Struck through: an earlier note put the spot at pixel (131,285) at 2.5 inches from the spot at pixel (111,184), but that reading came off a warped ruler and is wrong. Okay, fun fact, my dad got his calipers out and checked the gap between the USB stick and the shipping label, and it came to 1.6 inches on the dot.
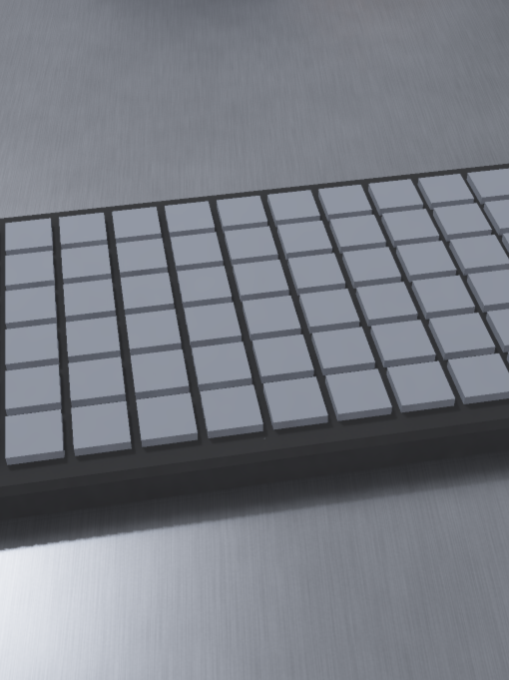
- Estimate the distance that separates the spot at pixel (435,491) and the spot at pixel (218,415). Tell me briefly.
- approx 2.6 inches
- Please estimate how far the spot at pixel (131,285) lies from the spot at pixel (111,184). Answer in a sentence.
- I'd say 3.4 inches.
